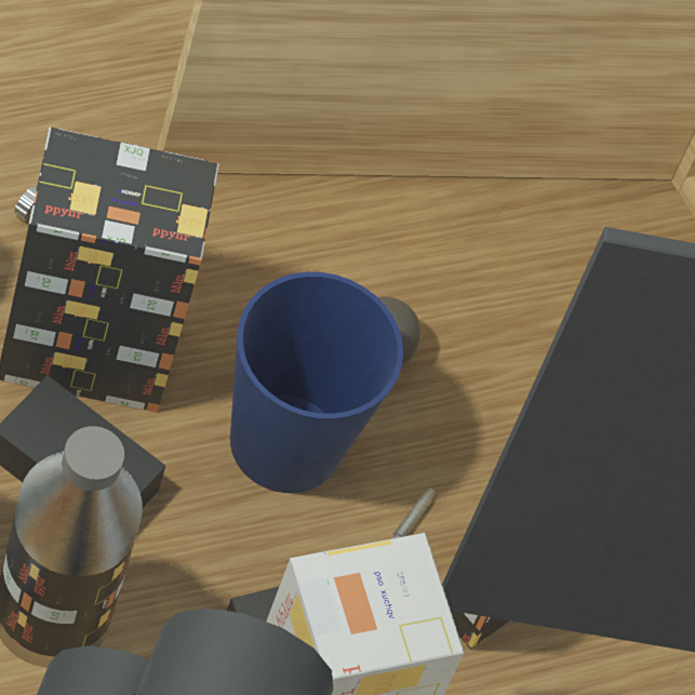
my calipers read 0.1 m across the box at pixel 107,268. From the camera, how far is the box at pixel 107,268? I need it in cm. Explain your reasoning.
True size = 10.0 cm (as stated)
Endpoints: (22, 252), (193, 289)
Size in pixels = √((193 − 22)² + (289 − 252)²) = 175 px
Focal length ≈ 3890 px
Depth = focal length × true size / size in pixels = 3890 × 10.0 / 175 = 222.3 cm
